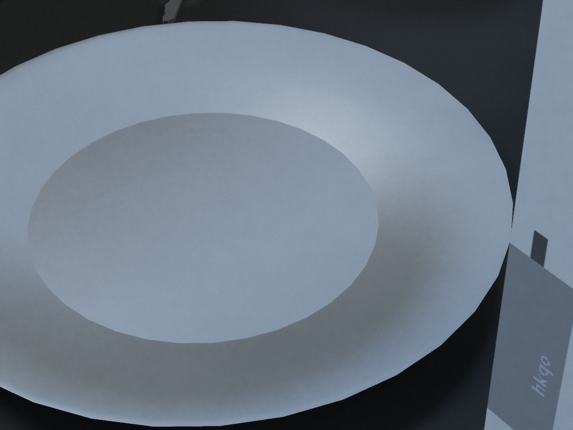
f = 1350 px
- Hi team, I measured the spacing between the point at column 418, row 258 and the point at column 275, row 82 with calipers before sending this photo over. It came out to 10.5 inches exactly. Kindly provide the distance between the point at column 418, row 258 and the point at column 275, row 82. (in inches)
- 10.5 inches.
